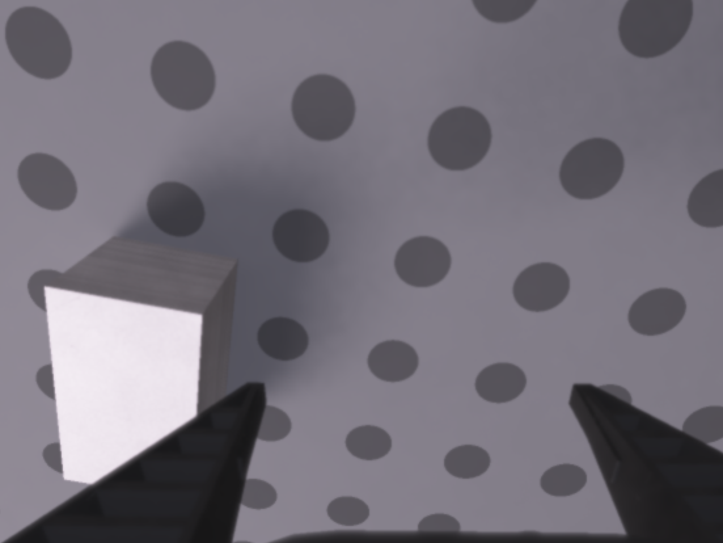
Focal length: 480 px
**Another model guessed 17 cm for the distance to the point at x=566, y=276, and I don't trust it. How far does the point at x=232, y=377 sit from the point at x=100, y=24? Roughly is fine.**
11 cm

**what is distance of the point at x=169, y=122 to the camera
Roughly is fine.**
13 cm

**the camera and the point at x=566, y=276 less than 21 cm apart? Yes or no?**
yes

